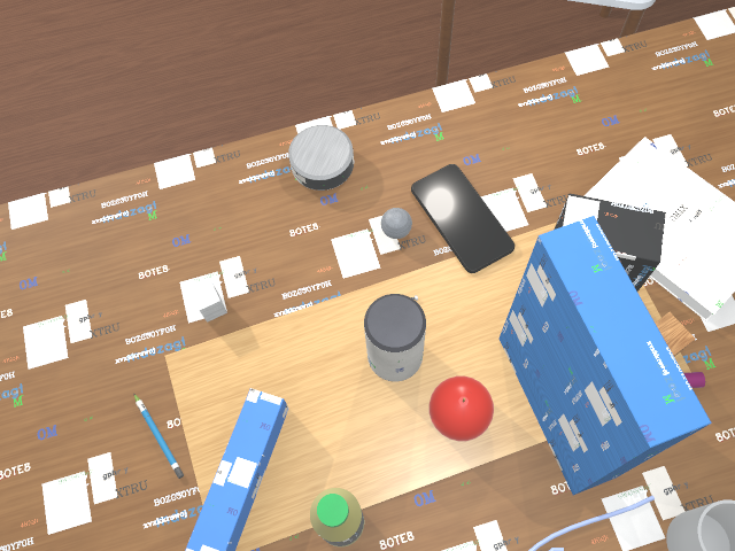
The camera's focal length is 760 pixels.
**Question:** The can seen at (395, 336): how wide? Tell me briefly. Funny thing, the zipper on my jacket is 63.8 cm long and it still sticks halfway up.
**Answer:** Looks like 6.1 cm.

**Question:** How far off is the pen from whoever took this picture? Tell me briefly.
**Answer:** Around 87.3 cm.

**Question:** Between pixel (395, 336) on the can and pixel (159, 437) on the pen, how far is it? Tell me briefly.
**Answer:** About 30.9 cm, straight-line.

